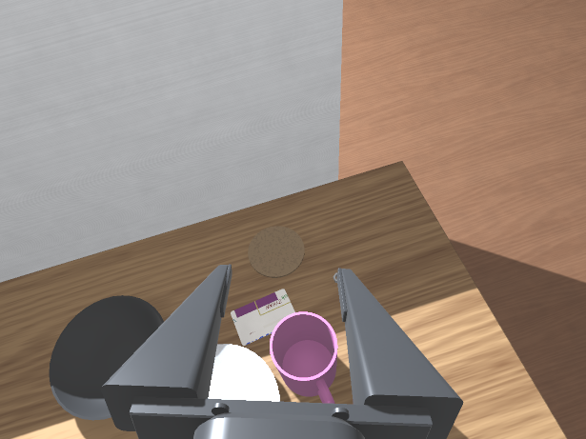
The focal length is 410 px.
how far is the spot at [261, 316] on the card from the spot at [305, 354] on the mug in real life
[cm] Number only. 8.3
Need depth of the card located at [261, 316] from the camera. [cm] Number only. 58.1
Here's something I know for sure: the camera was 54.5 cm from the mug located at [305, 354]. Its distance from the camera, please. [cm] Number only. 54.5
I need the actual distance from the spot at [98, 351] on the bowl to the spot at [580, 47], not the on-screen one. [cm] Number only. 204.1
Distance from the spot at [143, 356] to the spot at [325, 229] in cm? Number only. 52.9
